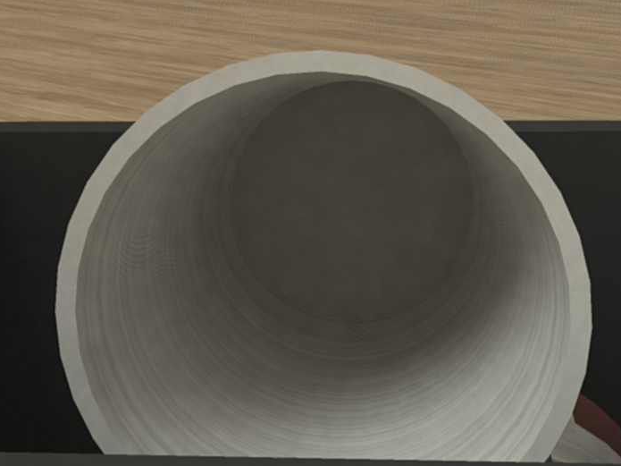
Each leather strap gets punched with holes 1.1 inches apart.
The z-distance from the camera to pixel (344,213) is 12.4 inches.
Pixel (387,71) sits 8.5 inches from the camera.
